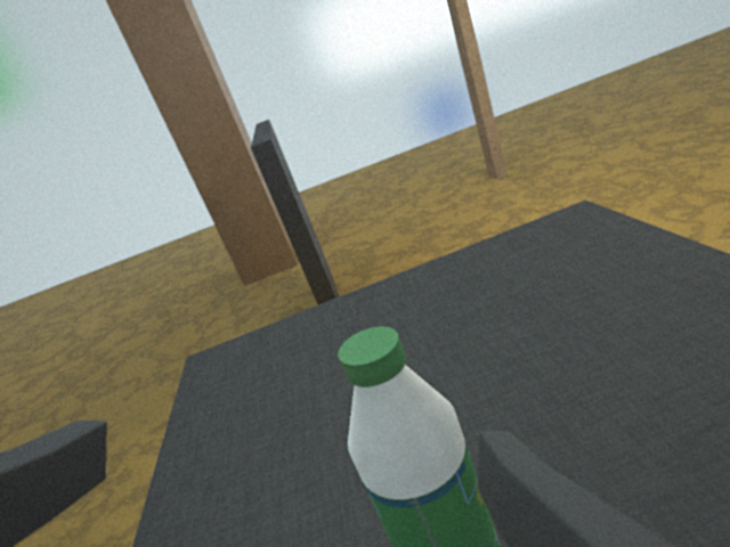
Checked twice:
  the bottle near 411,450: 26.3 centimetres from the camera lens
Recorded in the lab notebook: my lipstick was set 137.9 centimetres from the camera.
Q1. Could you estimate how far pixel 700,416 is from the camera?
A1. The depth is 39.4 centimetres.

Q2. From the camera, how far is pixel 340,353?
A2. That's 27.1 centimetres.

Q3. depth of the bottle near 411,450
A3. The camera is 26.3 centimetres from the bottle near 411,450.

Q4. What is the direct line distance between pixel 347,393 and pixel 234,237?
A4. Straight line: 273.9 centimetres.

